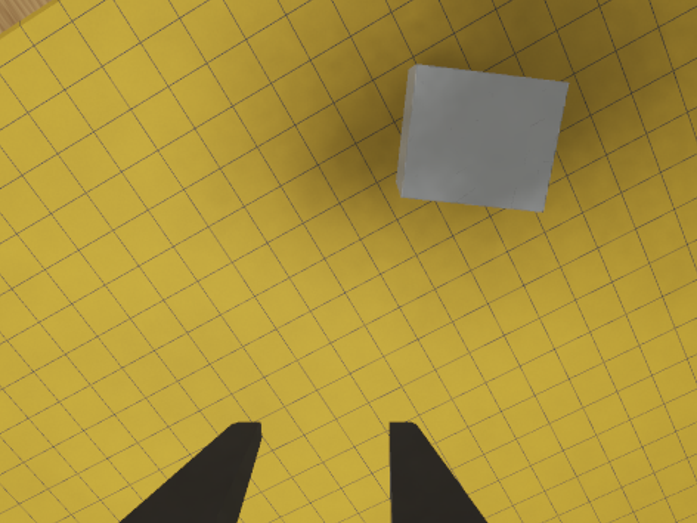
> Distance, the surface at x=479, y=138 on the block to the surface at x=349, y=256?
2.7 in.
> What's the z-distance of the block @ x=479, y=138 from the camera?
6.5 in.
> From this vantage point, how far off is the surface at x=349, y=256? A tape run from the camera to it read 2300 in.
That 2300 in doesn't fit this picture. I'd estimate 8.4 in.
